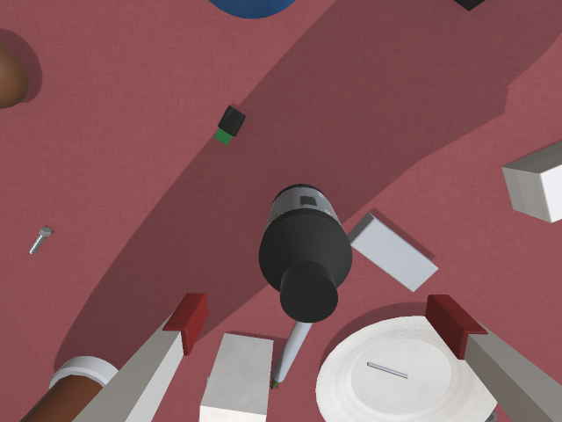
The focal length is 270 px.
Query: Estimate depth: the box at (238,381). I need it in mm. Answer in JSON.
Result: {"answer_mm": 266}
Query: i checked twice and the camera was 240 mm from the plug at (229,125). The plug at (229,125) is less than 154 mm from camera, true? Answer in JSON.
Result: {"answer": false}
